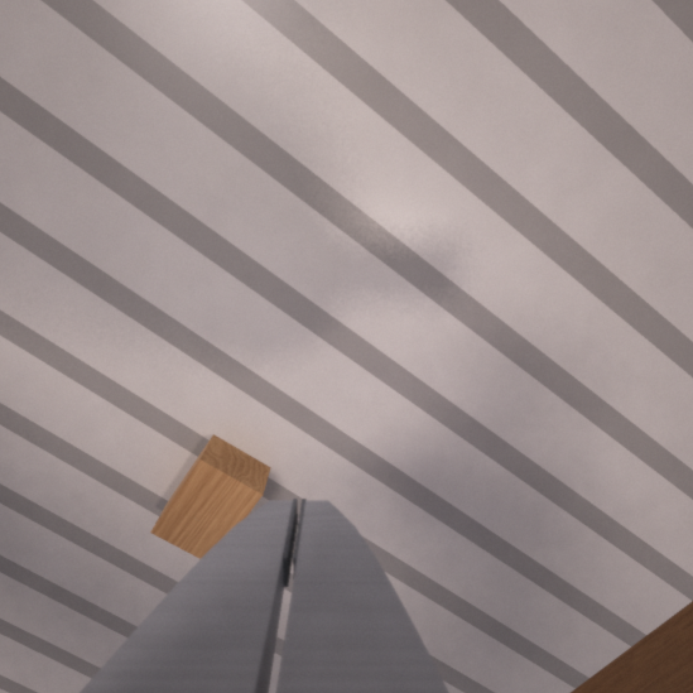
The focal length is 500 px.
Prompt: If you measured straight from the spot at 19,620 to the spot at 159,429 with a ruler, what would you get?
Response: 17.4 cm

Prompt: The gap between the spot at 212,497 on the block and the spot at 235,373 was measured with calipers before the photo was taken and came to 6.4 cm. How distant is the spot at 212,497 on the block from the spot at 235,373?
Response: 6.4 cm

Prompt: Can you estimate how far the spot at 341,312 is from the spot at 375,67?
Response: 10.6 cm

